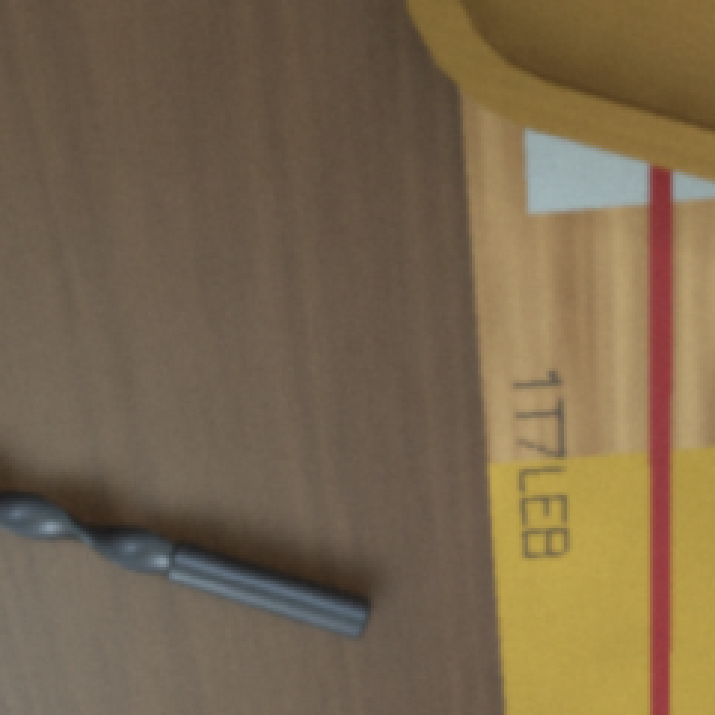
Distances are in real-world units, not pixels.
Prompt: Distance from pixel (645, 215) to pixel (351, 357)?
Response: roughly 4.4 centimetres

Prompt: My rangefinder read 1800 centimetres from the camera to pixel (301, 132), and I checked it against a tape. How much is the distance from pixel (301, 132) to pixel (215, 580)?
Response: roughly 6.5 centimetres

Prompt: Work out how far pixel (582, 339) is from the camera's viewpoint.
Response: roughly 15.7 centimetres

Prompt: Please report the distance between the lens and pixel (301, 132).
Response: I think there's been a mix-up: it looks like 15.2 centimetres, not 1800 centimetres.

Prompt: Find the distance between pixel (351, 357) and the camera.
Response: roughly 16.2 centimetres

